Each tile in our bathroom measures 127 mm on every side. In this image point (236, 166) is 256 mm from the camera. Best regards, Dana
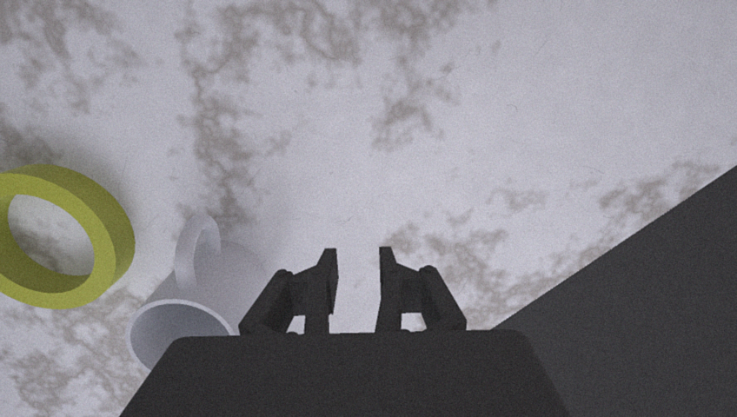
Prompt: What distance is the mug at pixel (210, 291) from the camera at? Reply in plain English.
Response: 221 mm from the camera.

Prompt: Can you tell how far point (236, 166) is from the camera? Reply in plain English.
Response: The camera is 256 mm from point (236, 166).

